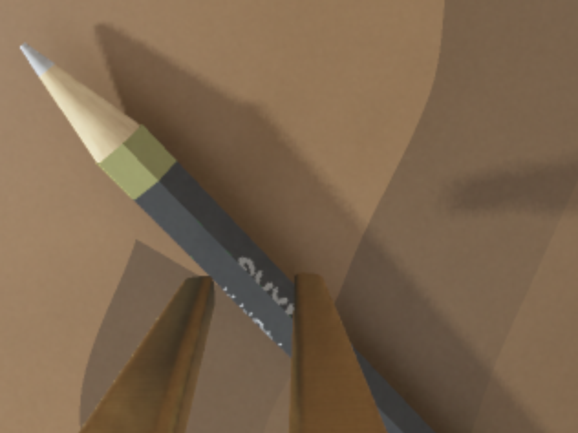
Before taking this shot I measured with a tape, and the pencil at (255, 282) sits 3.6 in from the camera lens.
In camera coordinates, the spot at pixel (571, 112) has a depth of 3.4 in.
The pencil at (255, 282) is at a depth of 3.6 in.
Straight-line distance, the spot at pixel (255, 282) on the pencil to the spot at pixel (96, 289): 1 in.
